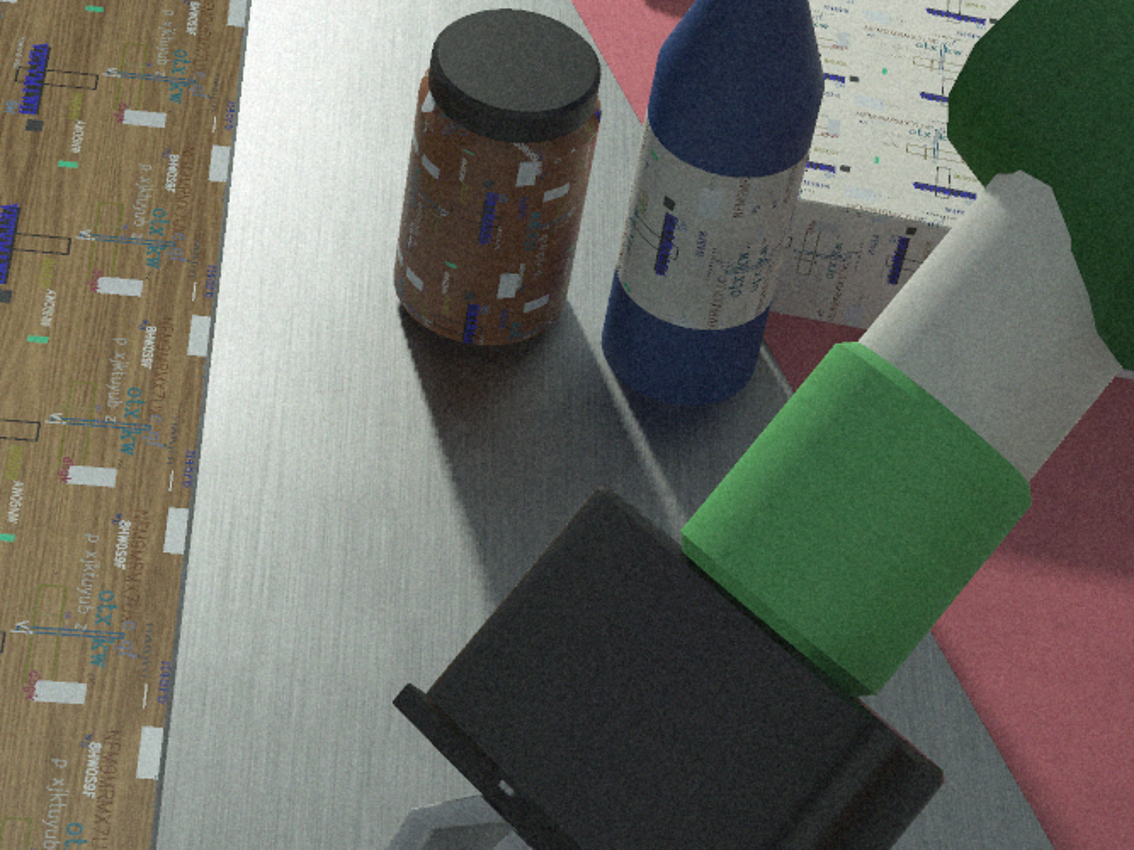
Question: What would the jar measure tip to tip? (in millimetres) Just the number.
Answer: 127

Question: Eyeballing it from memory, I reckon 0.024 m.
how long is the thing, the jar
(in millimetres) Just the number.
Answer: 127

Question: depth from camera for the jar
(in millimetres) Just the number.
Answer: 1107

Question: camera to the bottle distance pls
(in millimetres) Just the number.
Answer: 1084

